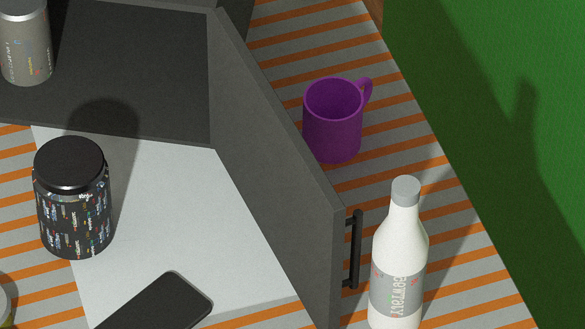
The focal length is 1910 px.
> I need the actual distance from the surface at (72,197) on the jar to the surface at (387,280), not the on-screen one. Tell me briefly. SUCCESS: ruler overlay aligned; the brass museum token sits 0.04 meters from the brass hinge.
Around 0.36 meters, point to point.
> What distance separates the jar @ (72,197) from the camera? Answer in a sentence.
Its depth is about 2.1 meters.
